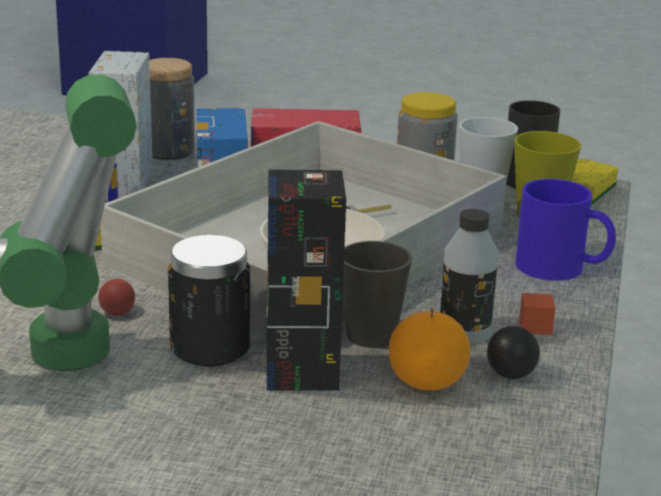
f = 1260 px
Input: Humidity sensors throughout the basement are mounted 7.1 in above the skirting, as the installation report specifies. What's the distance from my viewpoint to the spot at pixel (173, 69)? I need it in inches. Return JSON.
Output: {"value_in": 68.7}
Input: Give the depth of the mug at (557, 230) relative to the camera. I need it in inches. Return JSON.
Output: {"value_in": 57}
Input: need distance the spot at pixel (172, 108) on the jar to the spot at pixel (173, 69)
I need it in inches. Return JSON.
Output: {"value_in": 2.1}
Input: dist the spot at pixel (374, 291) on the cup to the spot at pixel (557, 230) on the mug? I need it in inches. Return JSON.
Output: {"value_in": 11}
